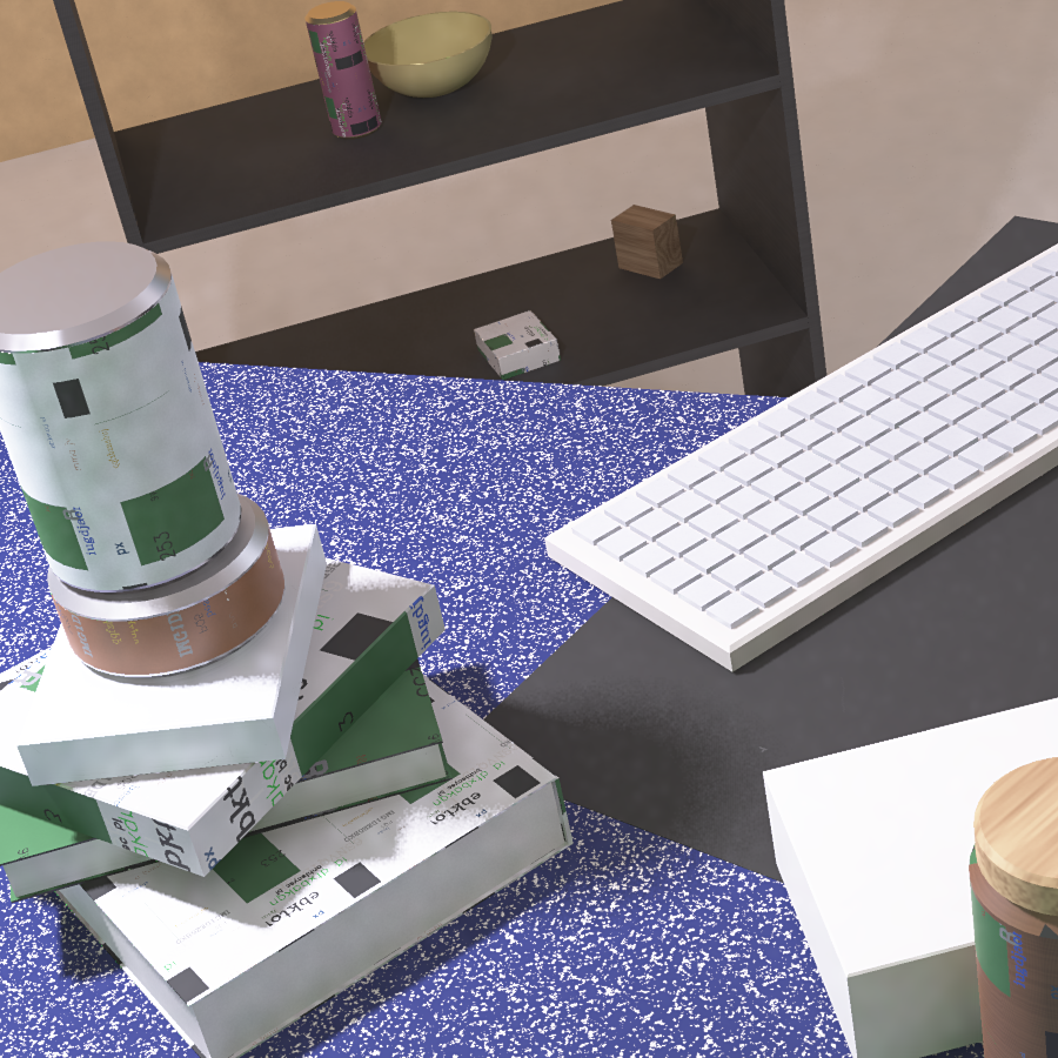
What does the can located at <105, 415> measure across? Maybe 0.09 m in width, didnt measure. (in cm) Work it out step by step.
Distance: about 78.6 cm
Opposite edges: (7, 448), (205, 388)
Apparent size = sqrt((205 - 7)^2 + (448 - 388)^2) = 207 px
Focal length: about 2210 px
Actual size = distance * apparent size / focal length = 78.6 * 207 / 2210 = 7.4 cm
